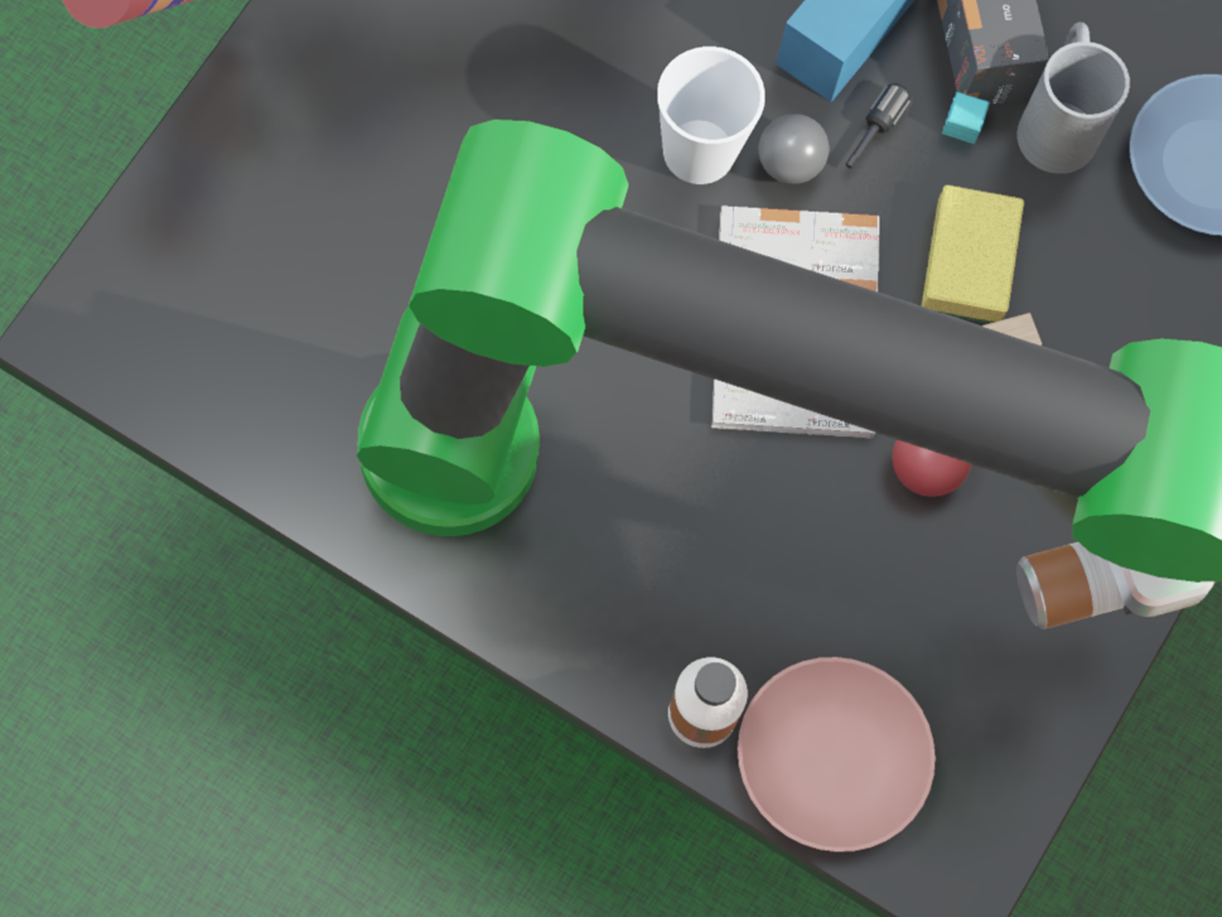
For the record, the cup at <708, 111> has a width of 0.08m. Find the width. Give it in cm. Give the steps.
Actual size = 8.0 cm (from the question)
So the width is 8.0 cm.
